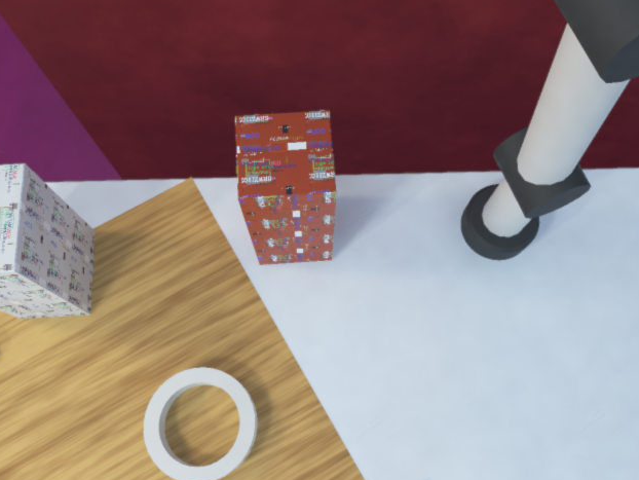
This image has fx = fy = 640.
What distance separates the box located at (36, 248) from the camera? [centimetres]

53cm

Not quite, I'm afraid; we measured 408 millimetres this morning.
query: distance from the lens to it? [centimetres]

40.8cm

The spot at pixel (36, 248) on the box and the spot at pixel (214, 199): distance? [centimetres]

16cm

